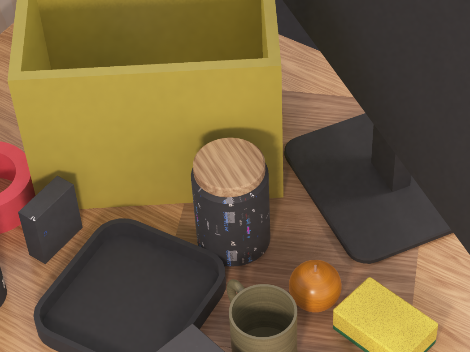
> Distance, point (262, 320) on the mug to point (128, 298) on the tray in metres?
0.16 m
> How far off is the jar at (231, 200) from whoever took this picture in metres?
1.37 m
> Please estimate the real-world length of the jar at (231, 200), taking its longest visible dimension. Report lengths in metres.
0.15 m
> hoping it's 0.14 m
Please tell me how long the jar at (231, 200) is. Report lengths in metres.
0.15 m
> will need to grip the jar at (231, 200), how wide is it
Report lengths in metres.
0.09 m
